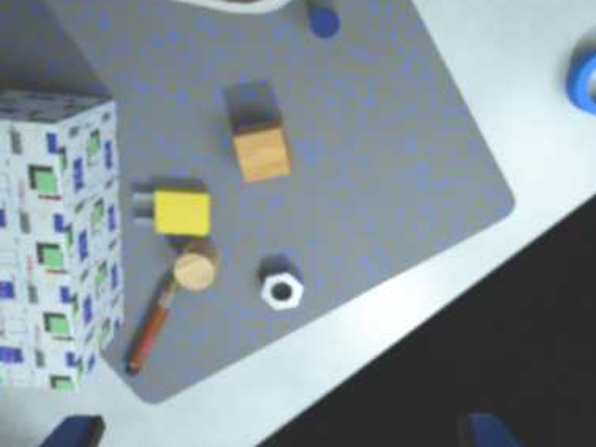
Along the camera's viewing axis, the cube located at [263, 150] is 38.5 cm out.
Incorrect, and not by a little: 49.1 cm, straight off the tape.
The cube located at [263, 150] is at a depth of 49.1 cm.
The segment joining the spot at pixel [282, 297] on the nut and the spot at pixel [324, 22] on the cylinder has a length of 29.7 cm.
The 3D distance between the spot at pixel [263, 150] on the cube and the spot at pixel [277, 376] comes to 30 cm.
